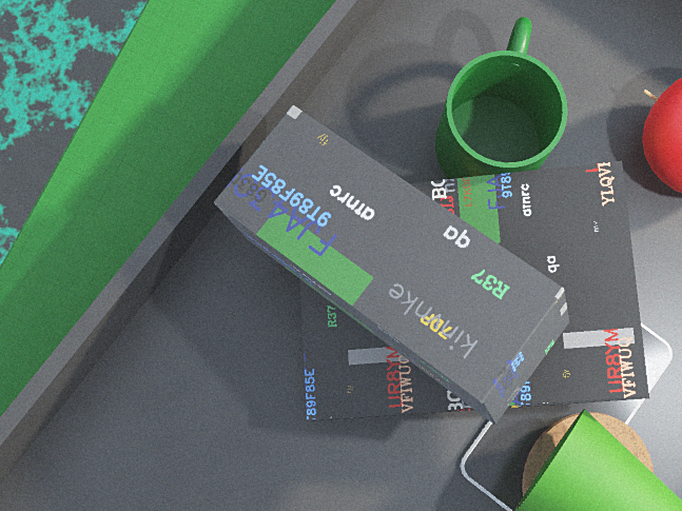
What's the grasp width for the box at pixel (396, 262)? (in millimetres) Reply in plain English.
Close to 77 mm.
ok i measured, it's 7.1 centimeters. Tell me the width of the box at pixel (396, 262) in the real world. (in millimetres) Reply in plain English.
That's given as 71 mm.
